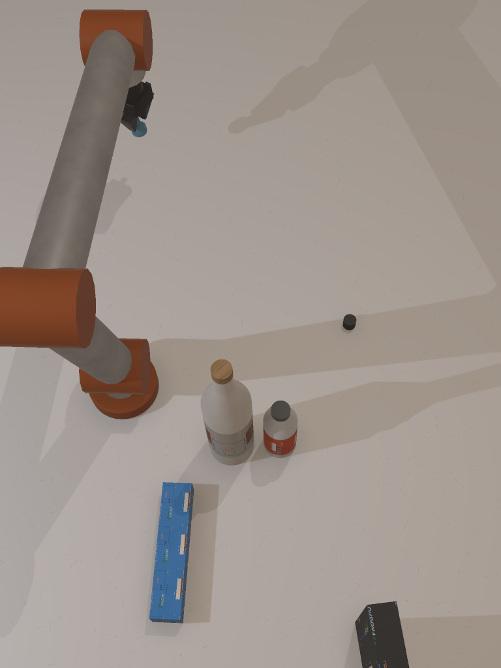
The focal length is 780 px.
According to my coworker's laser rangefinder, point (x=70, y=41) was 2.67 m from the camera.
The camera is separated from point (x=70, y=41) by 2.67 m.
